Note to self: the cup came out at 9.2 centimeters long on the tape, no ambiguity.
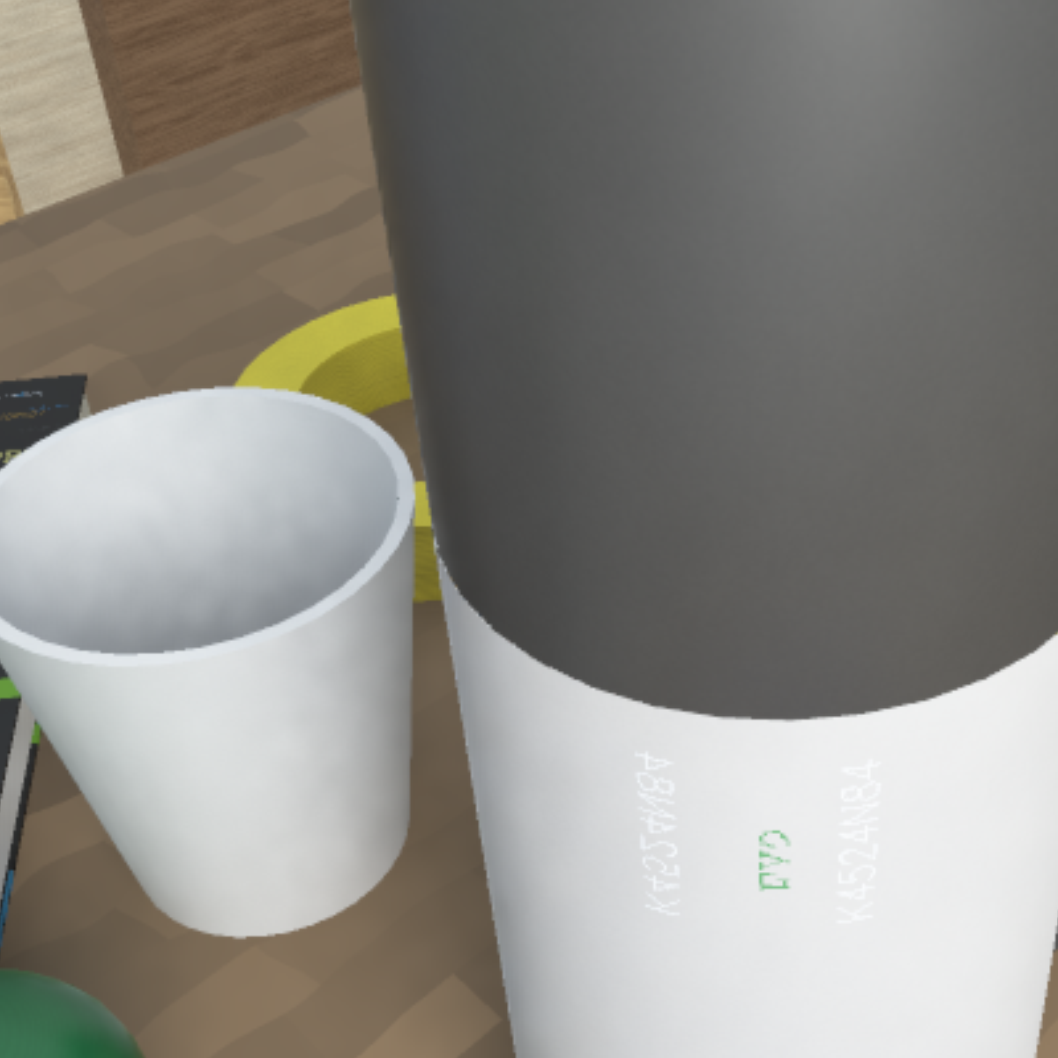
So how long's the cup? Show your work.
True size ≈ 9.2 cm (as stated)
There's nothing to calculate: the length is 9.2 cm.
